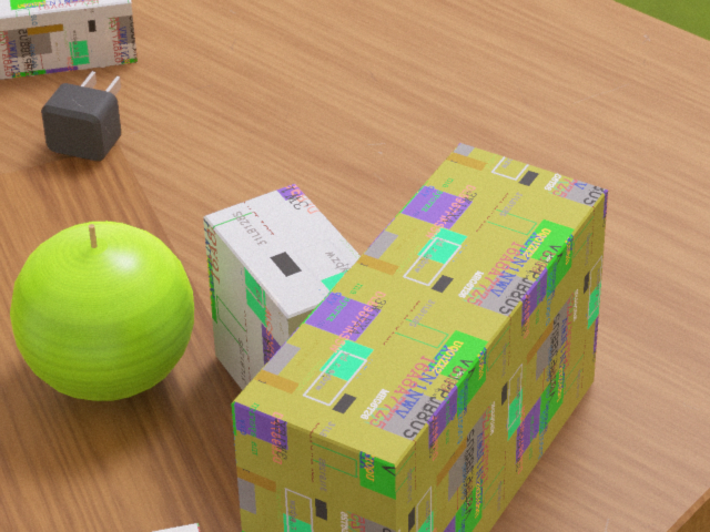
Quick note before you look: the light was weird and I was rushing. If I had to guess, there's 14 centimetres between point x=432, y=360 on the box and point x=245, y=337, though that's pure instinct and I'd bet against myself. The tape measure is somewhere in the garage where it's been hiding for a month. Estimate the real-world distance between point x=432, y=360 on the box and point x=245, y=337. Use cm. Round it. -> 13 centimetres
